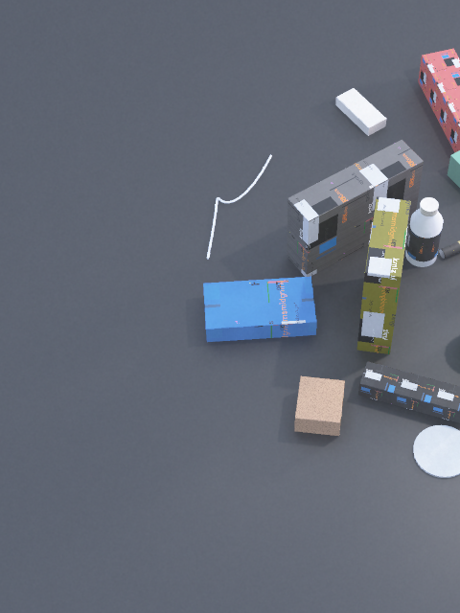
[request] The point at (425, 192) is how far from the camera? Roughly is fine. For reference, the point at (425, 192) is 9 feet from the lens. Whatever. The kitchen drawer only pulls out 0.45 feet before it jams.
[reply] Along the camera's viewing axis, the point at (425, 192) is 9 feet out.
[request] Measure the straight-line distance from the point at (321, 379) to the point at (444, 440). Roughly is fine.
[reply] Measured in 3D, the distance from the point at (321, 379) to the point at (444, 440) is 1 foot.
